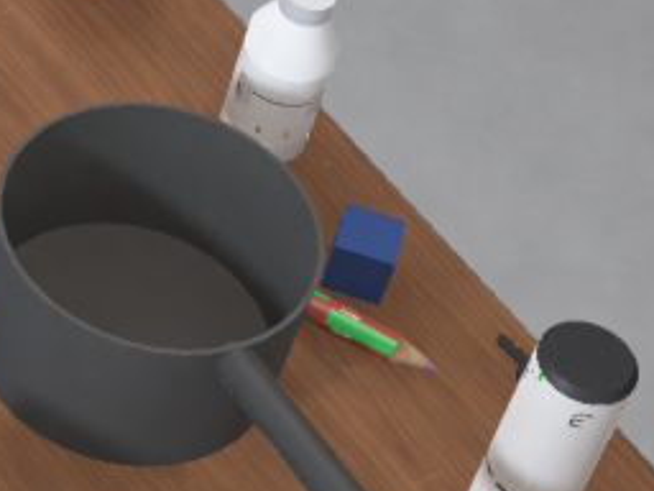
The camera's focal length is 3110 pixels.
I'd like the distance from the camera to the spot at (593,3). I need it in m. 3.26 meters
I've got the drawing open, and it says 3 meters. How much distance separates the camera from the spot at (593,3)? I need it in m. 3 meters
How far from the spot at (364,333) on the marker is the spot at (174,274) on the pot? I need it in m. 0.1 meters
